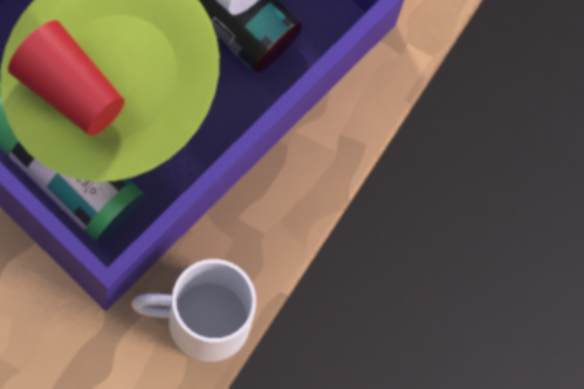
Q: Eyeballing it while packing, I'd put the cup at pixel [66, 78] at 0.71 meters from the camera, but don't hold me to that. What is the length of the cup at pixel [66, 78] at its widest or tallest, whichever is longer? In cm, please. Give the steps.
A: Distance ≈ 370.6 cm
Edge pixels: (24, 39), (117, 114)
Size in pixels = sqrt((117 - 24)^2 + (114 - 39)^2) = 119 px
Focal length ≈ 3960 px
Actual size = distance * size in pixels / focal length = 370.6 * 119 / 3960 = 11.1 cm
